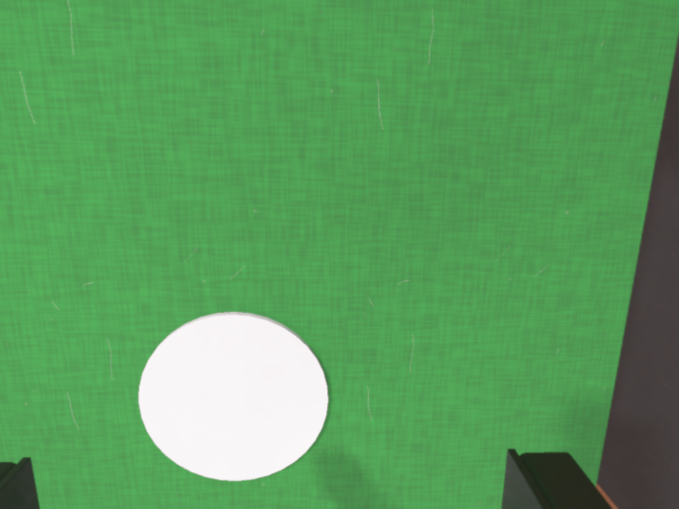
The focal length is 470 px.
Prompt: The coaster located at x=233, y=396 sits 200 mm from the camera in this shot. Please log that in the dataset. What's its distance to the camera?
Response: 200 mm

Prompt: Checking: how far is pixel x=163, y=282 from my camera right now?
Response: 189 mm

